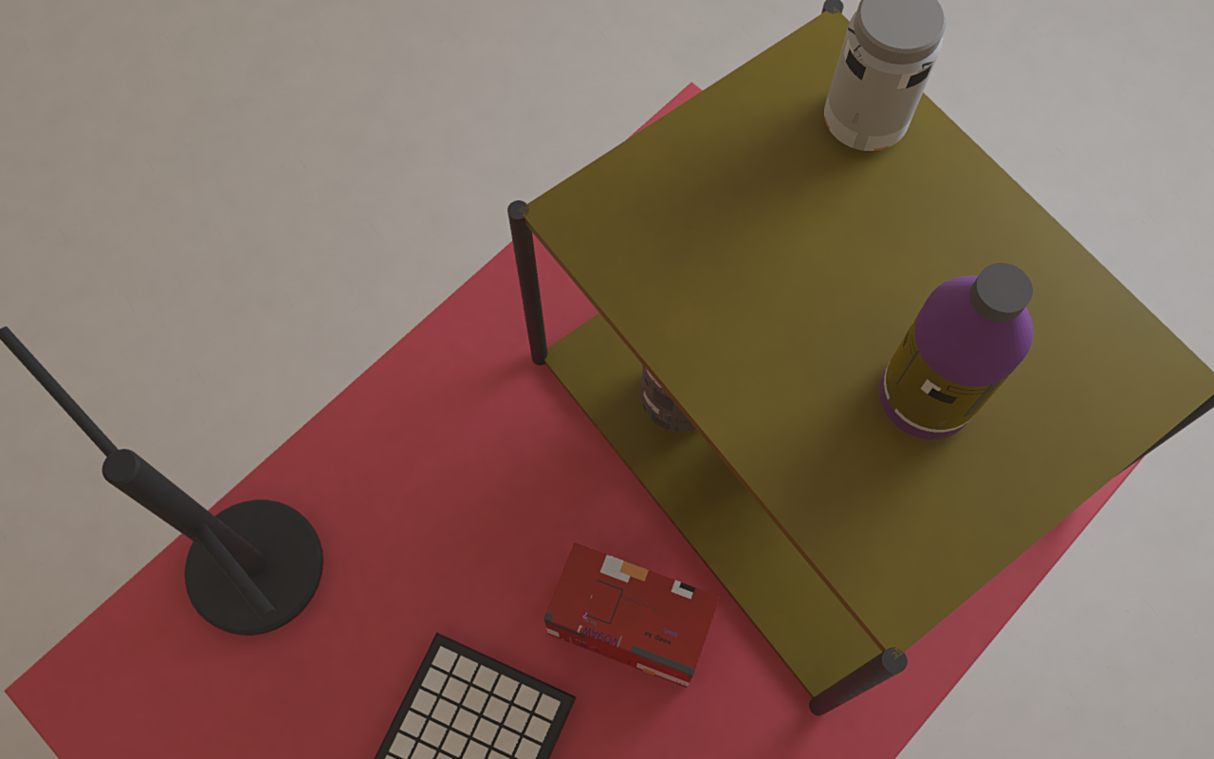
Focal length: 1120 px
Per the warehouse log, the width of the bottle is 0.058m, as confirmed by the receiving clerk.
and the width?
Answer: 0.058m wide.
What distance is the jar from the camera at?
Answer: The depth is 0.692m.
